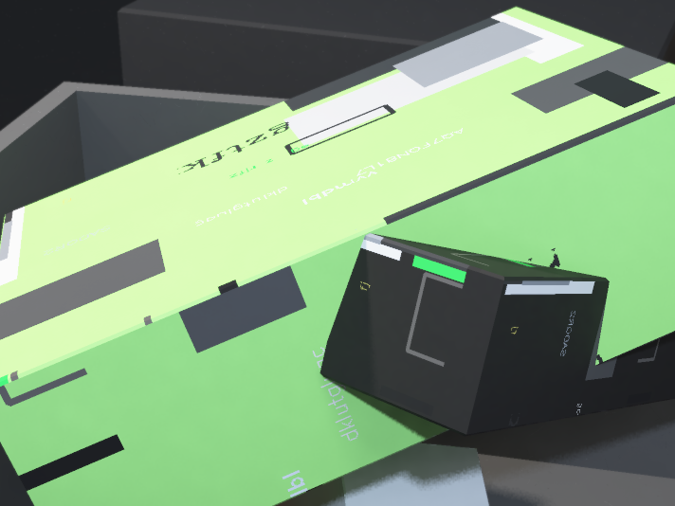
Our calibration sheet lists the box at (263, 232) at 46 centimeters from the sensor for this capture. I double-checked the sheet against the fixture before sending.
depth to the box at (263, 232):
46 centimeters.
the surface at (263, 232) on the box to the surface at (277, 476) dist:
8.8 centimeters.
